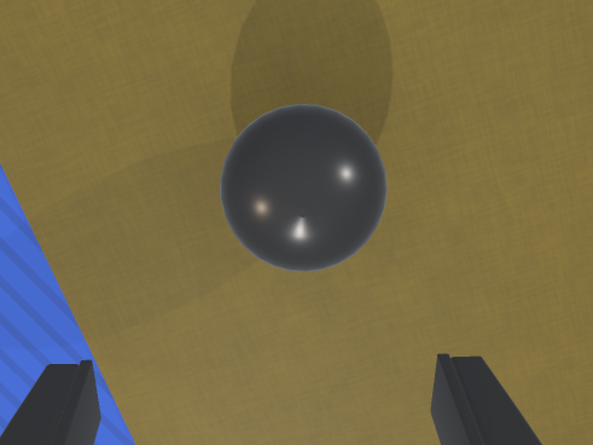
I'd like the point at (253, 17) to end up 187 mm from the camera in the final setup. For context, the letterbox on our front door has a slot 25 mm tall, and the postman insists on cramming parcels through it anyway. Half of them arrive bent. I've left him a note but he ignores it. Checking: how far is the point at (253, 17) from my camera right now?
Roughly 252 mm
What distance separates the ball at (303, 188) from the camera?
Roughly 213 mm
